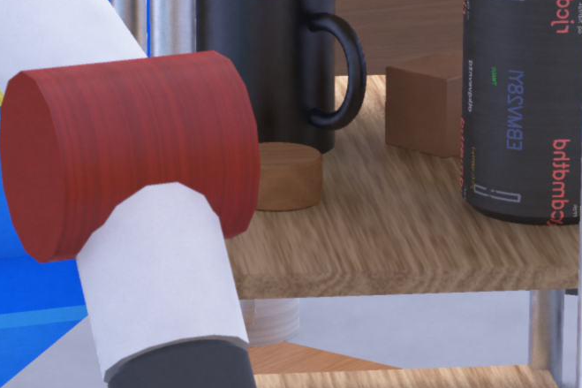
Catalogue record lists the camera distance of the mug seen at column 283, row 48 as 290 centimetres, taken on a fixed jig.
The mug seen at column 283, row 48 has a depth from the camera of 290 centimetres.
